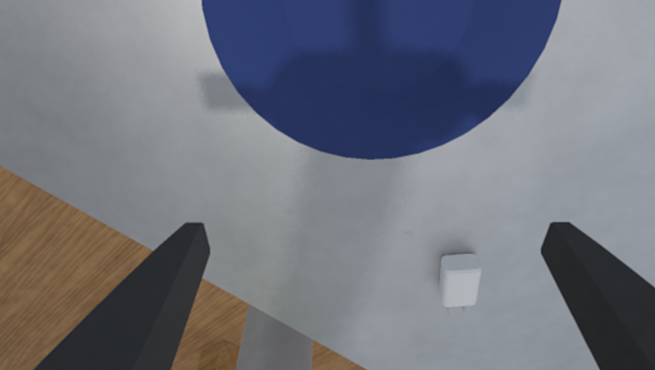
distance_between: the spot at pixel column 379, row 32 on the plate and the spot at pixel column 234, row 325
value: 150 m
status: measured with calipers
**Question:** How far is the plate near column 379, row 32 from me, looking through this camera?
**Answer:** 19.8 centimeters.

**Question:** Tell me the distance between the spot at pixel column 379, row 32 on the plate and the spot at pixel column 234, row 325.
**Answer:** I think there's been a mix-up: it looks like 145.5 centimeters, not 150 m.

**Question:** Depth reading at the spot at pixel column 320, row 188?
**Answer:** 26.6 centimeters.

